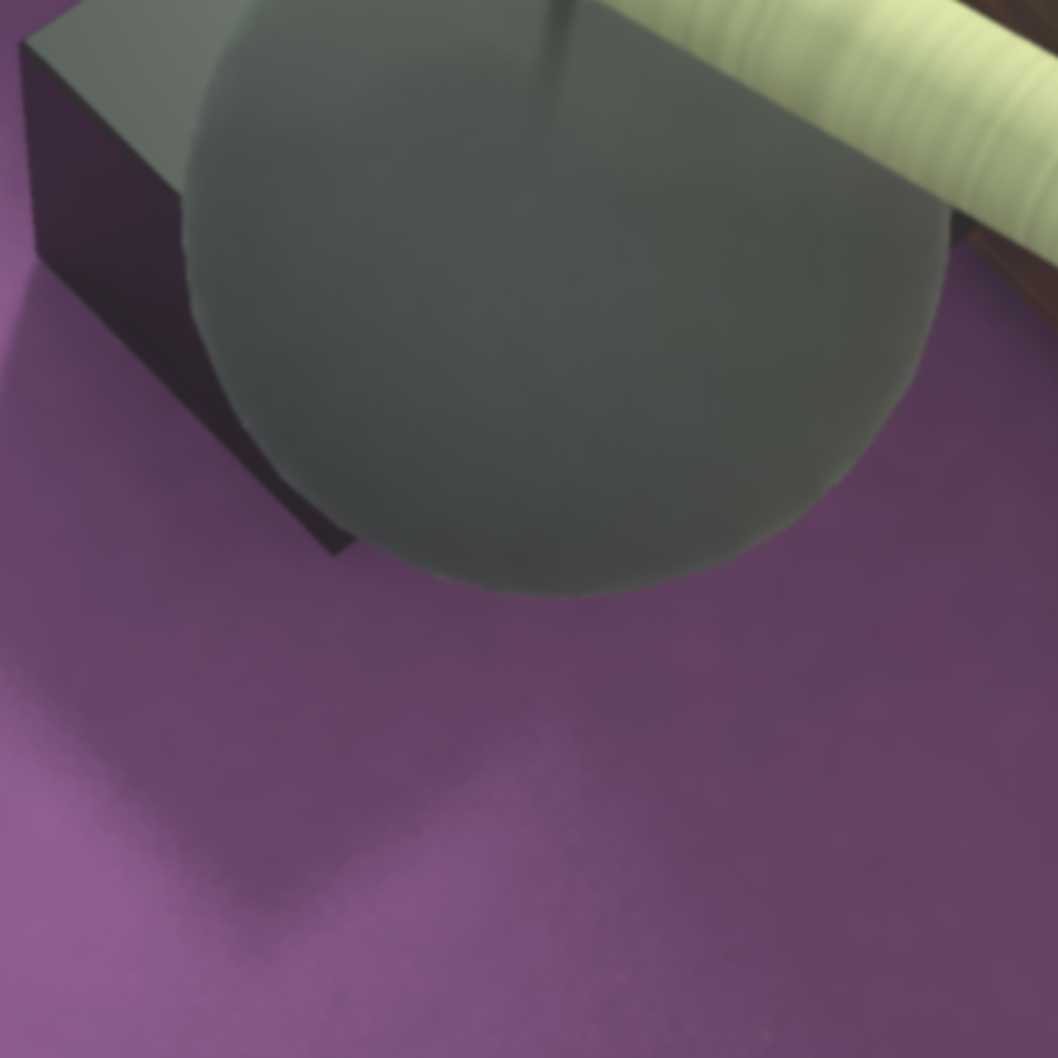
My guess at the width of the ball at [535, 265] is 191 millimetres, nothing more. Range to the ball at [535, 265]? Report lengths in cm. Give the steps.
Real size: about 6.3 cm
Edges: (199, 106), (840, 478)
Apparent size = sqrt((840 - 199)^2 + (478 - 106)^2) = 741 px
Focal length: about 4530 px
Depth = focal length * real size / apparent size = 4530 * 6.3 / 741 = 38.5 cm
